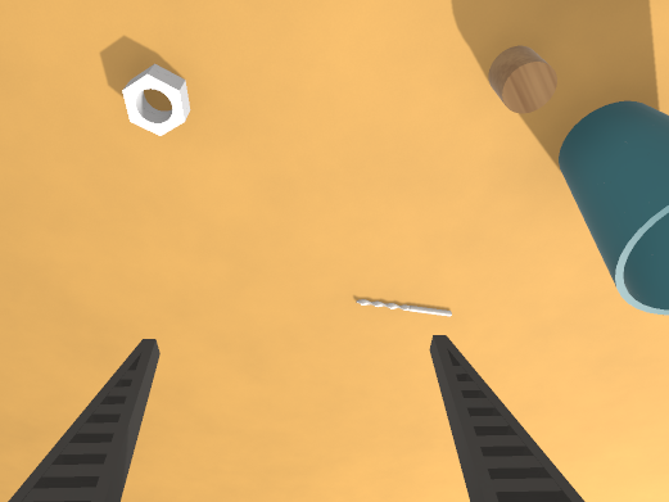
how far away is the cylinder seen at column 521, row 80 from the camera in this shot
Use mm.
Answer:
Looks like 209 mm.
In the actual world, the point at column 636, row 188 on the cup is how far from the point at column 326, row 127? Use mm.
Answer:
~135 mm
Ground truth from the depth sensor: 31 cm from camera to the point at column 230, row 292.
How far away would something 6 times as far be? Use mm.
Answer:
Going by the figure you gave, it's 1860 mm.
